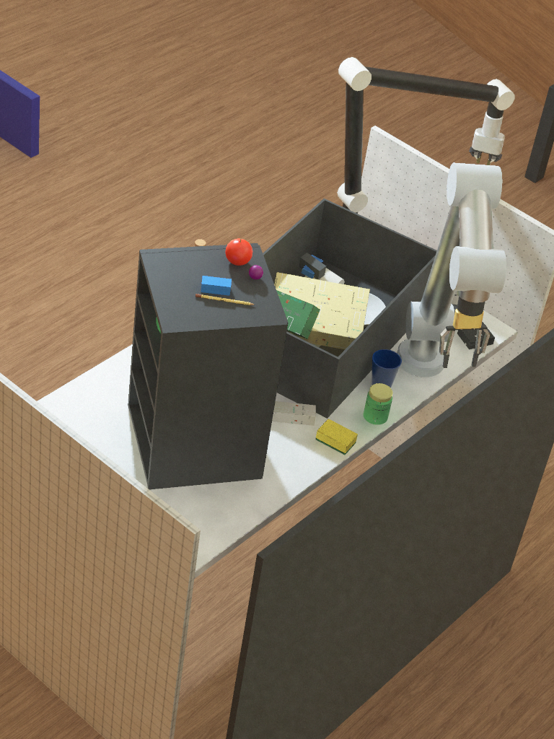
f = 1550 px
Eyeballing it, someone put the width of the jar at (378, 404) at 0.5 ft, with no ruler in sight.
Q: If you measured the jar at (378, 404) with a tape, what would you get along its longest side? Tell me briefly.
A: The overall length of the jar at (378, 404) works out to 0.4 ft.
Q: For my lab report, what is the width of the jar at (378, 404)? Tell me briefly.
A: Width-wise, the jar at (378, 404) comes in at 0.2 ft.
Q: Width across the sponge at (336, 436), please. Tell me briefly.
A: The span of the sponge at (336, 436) from edge to edge is 0.2 ft.
